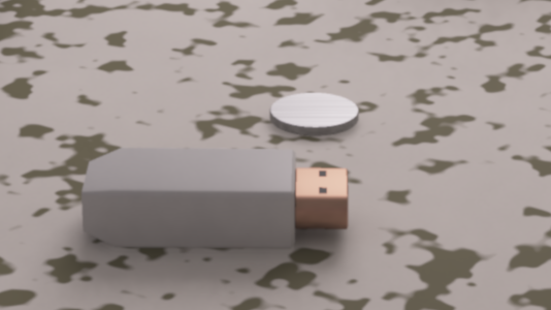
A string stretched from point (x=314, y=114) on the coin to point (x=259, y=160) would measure 47 millimeters.
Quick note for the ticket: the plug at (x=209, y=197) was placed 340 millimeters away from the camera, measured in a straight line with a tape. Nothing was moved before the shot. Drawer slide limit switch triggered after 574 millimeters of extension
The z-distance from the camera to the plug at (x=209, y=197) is 340 millimeters.
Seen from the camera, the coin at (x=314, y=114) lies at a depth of 393 millimeters.
